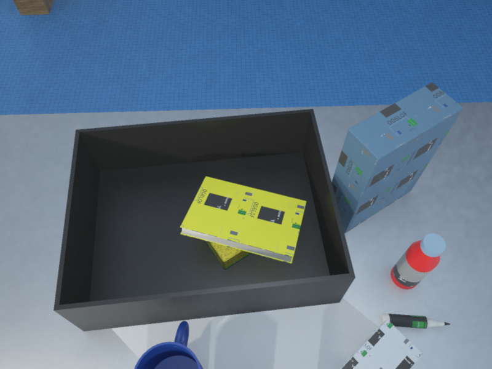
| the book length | 0.175 m |
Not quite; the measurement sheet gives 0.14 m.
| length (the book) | 0.14 m |
